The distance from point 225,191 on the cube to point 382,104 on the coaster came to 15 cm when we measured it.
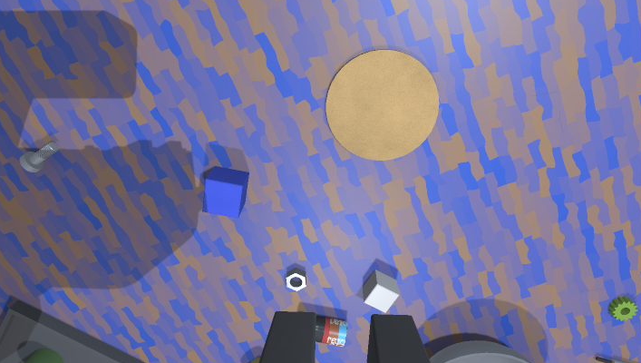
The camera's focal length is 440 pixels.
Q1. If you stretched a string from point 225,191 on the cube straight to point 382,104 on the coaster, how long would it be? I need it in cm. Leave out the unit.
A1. 15

